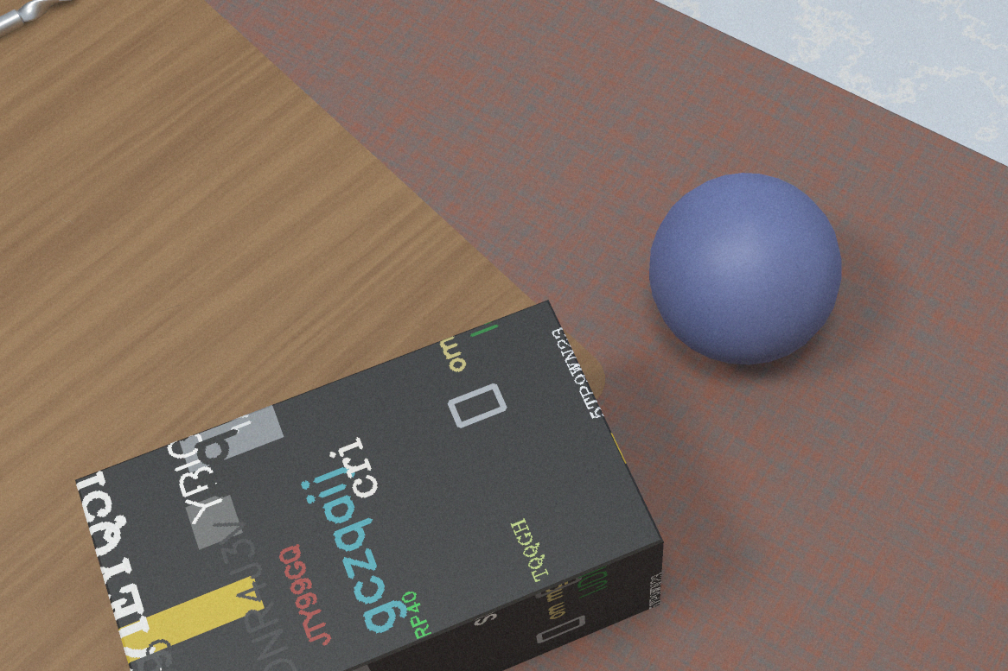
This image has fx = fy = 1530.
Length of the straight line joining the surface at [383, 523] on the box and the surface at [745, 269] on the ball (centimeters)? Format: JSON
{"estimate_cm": 14}

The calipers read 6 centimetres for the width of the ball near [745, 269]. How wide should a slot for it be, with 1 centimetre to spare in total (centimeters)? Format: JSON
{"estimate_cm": 7}

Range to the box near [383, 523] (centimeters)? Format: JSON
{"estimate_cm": 43}

